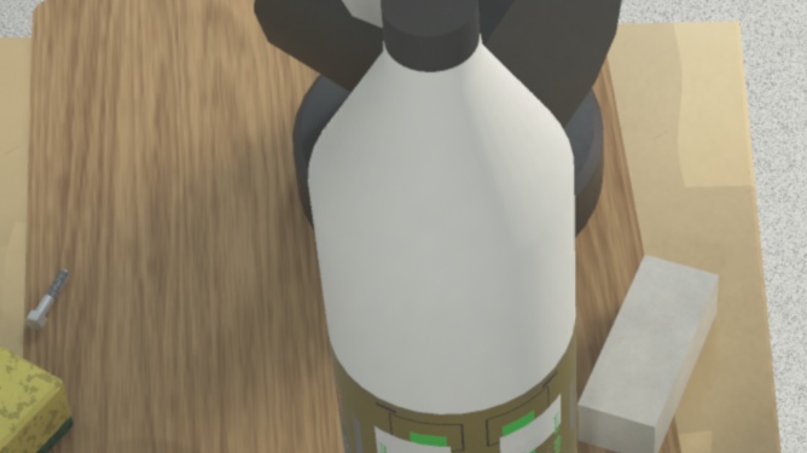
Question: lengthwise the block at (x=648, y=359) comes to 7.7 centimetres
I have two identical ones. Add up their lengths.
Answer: 15.4 centimetres

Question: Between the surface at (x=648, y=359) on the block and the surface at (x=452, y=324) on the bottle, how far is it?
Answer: 19.9 centimetres

